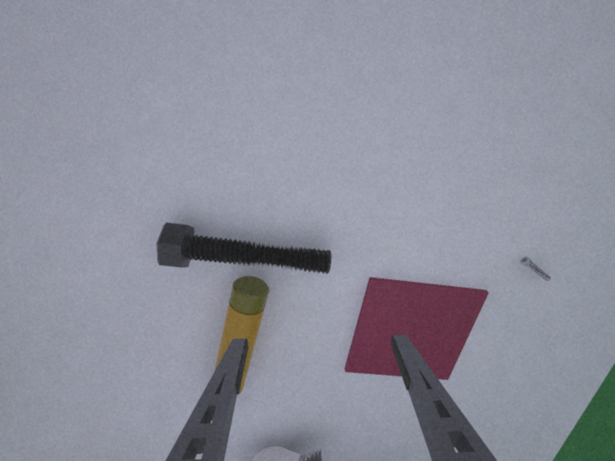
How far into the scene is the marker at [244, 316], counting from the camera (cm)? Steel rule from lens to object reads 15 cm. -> 15
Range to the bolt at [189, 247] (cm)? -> 13.8
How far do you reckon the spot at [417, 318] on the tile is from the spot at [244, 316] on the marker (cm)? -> 9.8
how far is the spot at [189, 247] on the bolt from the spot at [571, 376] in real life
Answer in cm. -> 25.7
